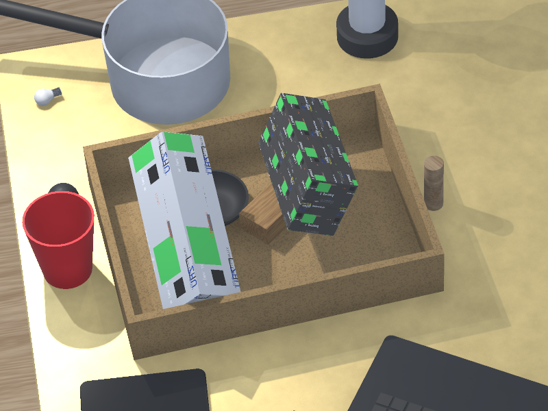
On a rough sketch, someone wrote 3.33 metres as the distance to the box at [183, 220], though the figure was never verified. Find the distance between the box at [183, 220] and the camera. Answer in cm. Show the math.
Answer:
Real size ≈ 9.8 cm
Opposite edges: (144, 224), (220, 207)
Size in pixels = √((220 - 144)² + (224 - 207)²) = 78 px
Focal length ≈ 2320 px
Depth = focal length · real size / size in pixels = 2320 · 9.8 / 78 = 291.5 cm
